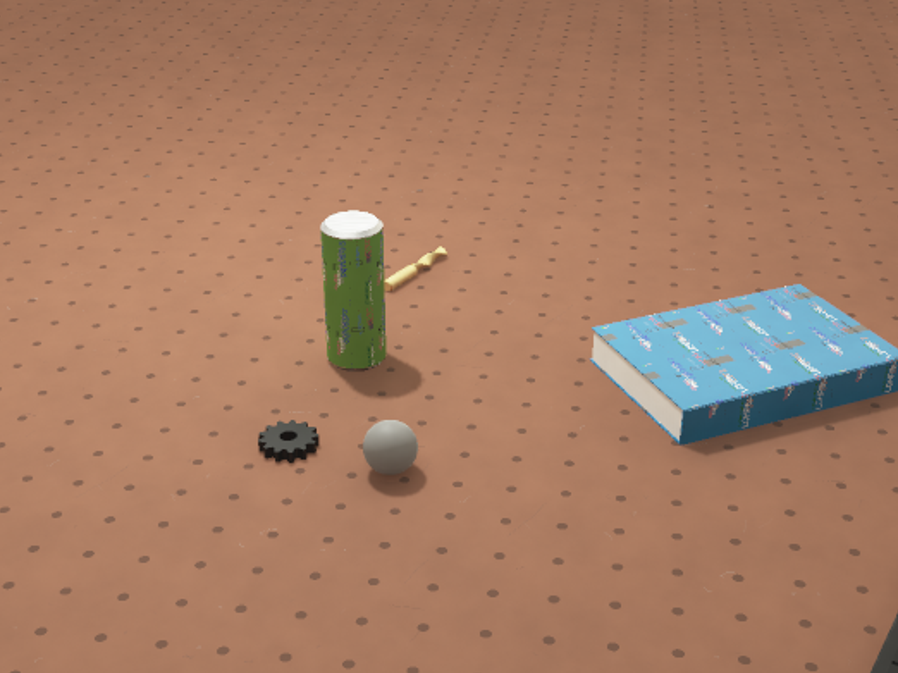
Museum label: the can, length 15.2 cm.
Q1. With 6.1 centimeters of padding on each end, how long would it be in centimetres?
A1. 27.4 centimeters

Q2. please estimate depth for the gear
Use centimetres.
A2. 113.4 centimeters

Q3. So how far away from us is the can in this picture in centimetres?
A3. 121.2 centimeters

